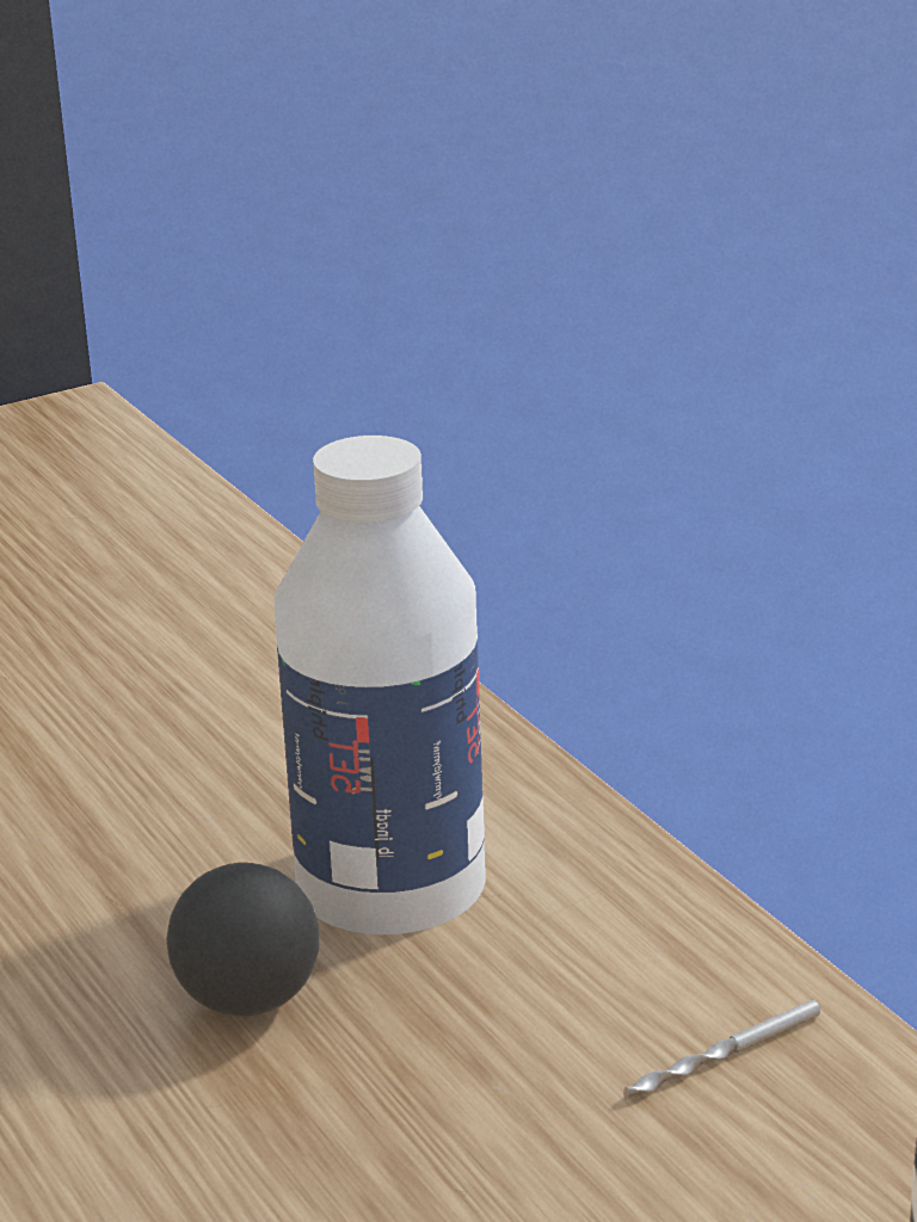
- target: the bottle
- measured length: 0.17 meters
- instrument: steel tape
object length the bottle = 0.17 meters
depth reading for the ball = 0.754 meters
